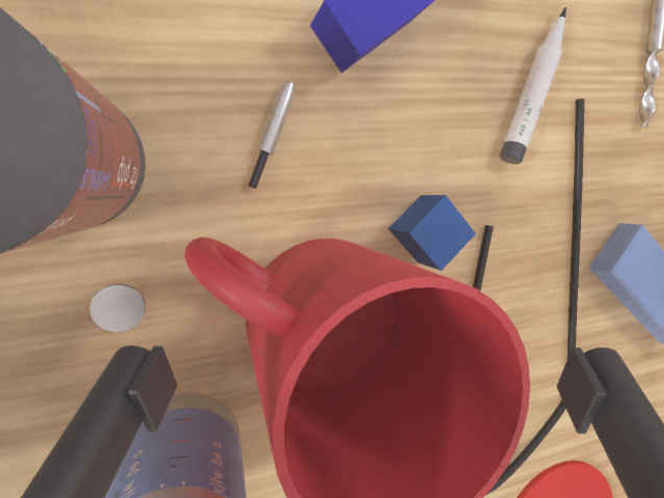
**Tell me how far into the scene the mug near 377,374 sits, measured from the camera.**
219 millimetres

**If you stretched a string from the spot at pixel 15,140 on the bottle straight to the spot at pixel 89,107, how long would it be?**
35 millimetres

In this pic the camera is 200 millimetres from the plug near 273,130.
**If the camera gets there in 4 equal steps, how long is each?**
50 millimetres

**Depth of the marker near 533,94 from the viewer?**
229 millimetres

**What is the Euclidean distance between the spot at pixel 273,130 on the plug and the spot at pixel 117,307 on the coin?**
108 millimetres

